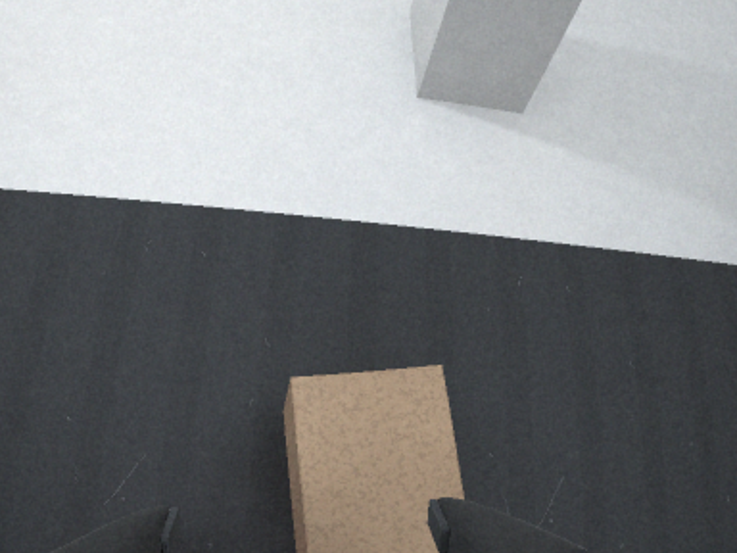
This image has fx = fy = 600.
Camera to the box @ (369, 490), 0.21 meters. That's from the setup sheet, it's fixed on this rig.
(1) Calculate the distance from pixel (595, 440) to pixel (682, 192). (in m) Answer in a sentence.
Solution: Taking depth into account, pixel (595, 440) and pixel (682, 192) are 1.61 meters apart.
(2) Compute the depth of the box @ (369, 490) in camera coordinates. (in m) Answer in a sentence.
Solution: The box @ (369, 490) is at a depth of 0.21 meters.
